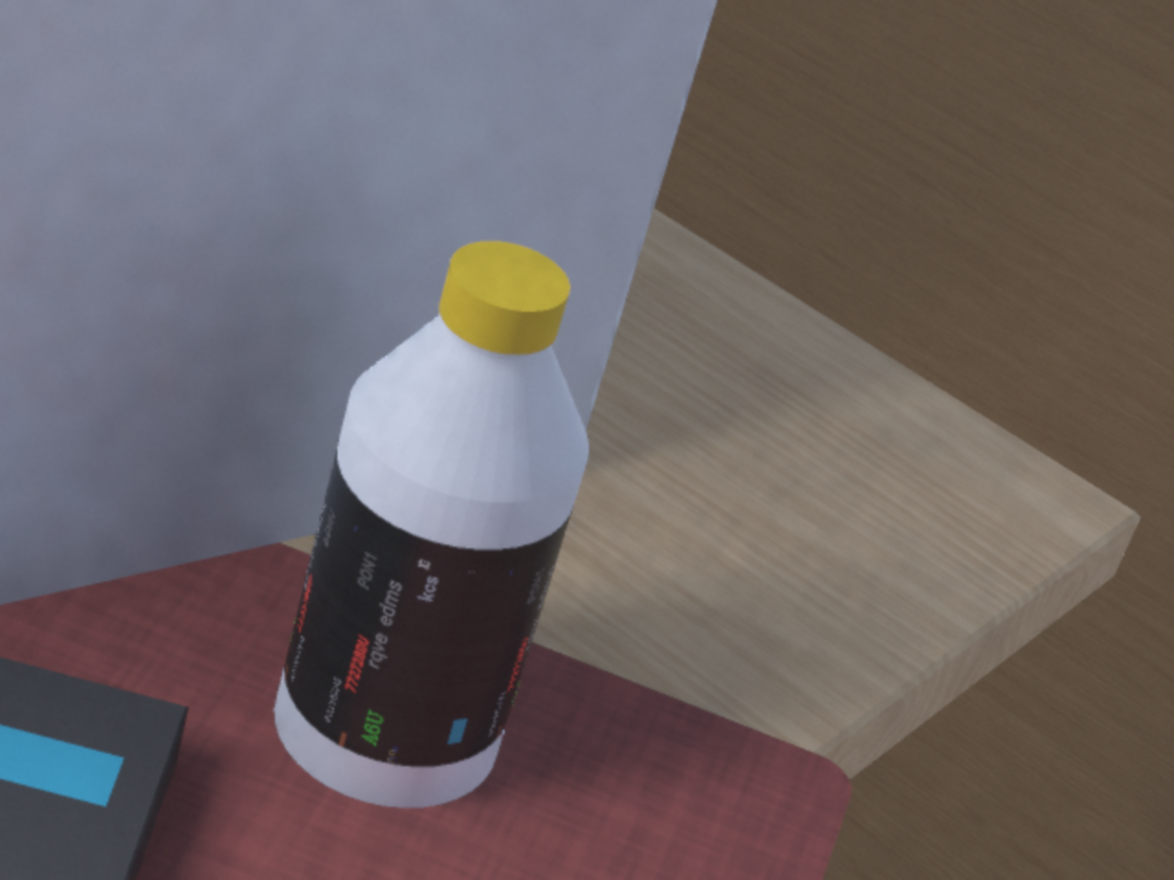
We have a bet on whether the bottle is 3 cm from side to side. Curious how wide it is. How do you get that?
Distance ~ 71.6 cm
Endpoints: (327, 494), (558, 552)
Size in pixels = sqrt((558 - 327)**2 + (552 - 494)**2) = 238 px
Focal length ~ 2830 px
Actual size = distance * size in pixels / focal length = 71.6 * 238 / 2830 = 6.0 cm
